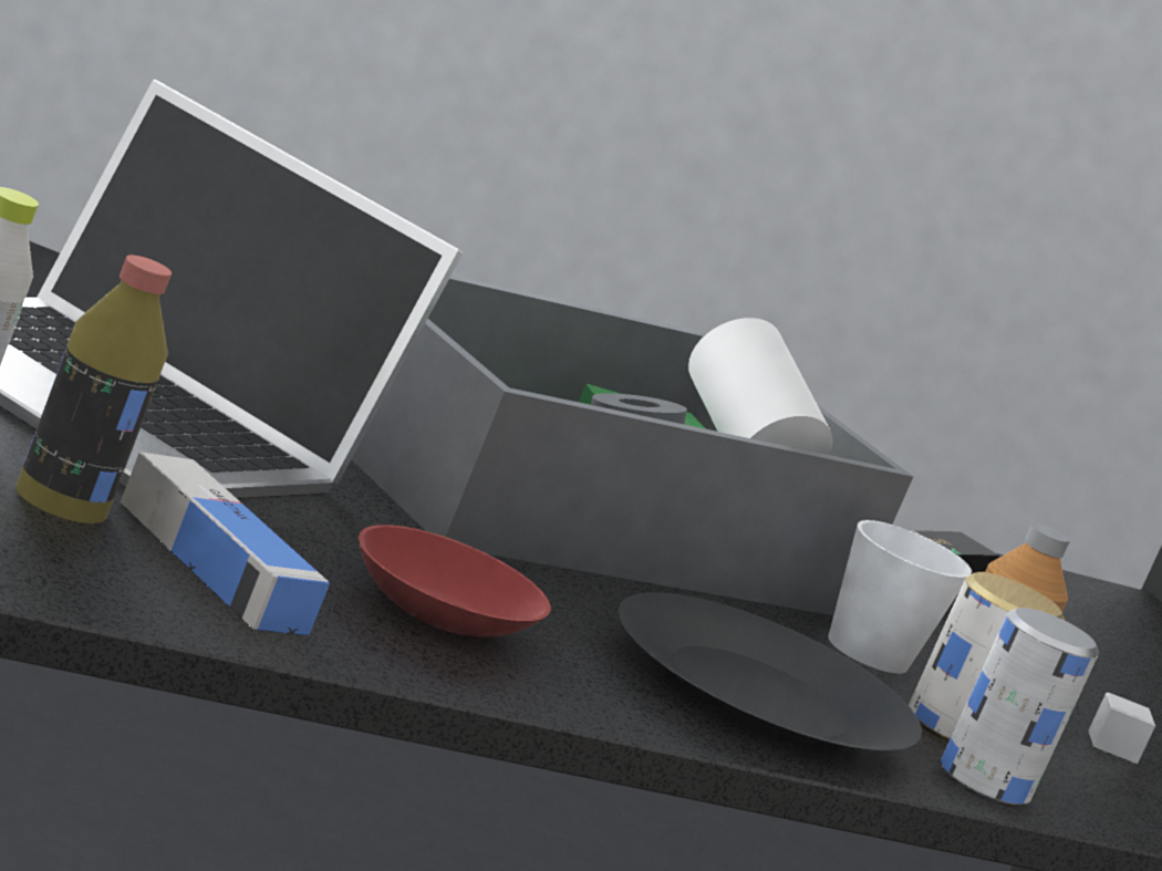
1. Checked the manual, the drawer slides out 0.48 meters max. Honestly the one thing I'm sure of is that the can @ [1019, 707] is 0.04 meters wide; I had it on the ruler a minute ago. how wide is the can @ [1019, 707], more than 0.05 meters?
no
